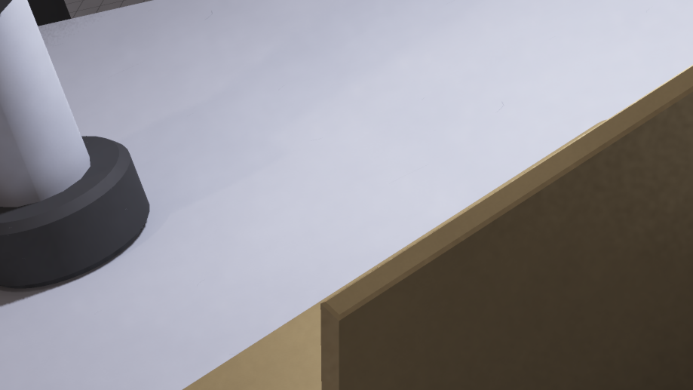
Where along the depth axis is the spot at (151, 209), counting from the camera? 1278 millimeters
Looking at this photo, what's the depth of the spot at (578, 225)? 818 millimeters
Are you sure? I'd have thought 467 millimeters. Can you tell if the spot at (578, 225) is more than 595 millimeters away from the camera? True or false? true
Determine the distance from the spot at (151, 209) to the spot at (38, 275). 71 millimeters
